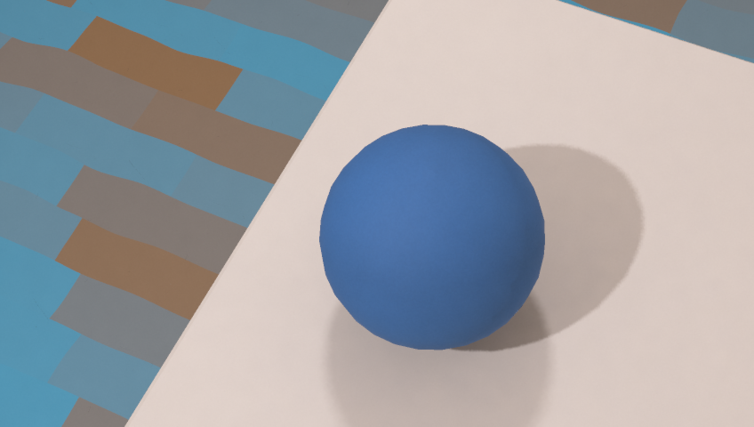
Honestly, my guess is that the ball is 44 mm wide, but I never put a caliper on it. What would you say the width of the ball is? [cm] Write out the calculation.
Distance ≈ 38.9 cm
Endpoints: (319, 237), (544, 237)
Size in the image = 544 − 319 = 225 px
Focal length ≈ 1350 px
Physical size = distance × size in the image ÷ focal length = 38.9 × 225 ÷ 1350 = 6.5 cm
